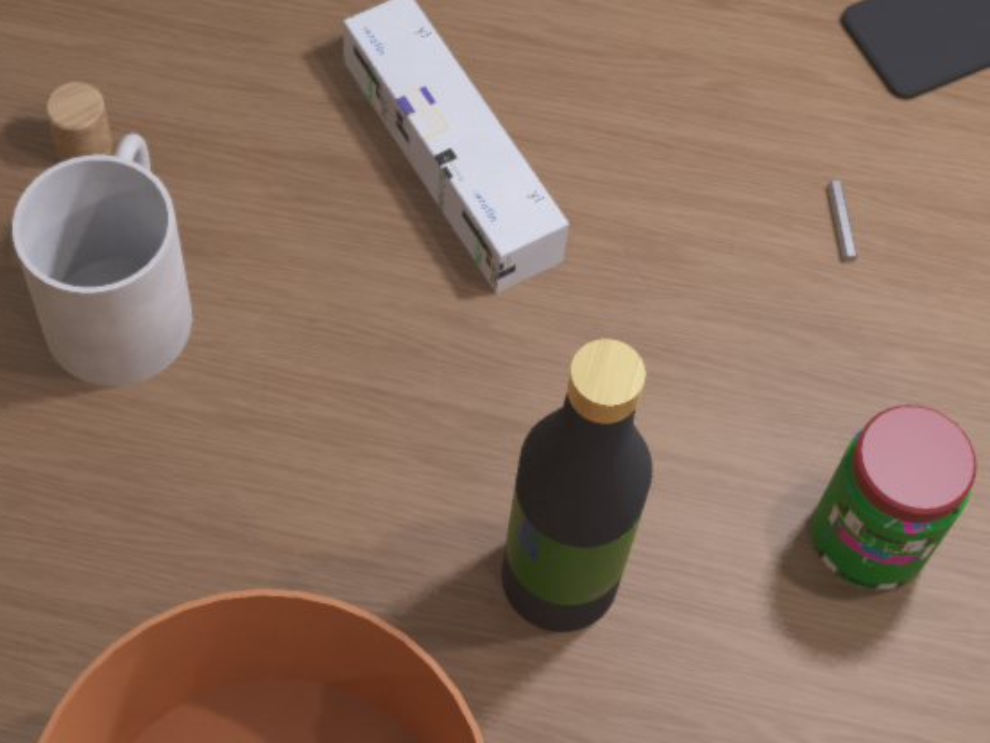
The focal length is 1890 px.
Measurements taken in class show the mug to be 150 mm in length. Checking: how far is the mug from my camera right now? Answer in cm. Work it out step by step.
True span ≈ 15.0 cm (as stated)
Edge pixels: (72, 160), (143, 378)
Span in pixels = √((143 − 72)² + (378 − 160)²) = 229 px
Depth = focal length × true span ÷ span in pixels = 1890 × 15.0 ÷ 229 = 123.8 cm
